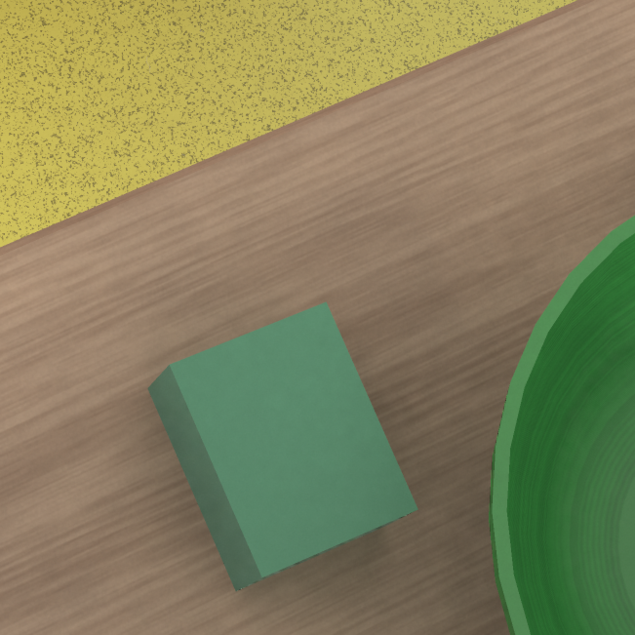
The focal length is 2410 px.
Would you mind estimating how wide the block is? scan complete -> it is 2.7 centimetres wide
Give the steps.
Real size ≈ 2.7 cm (as stated)
There's nothing to calculate: the width is 2.7 cm.
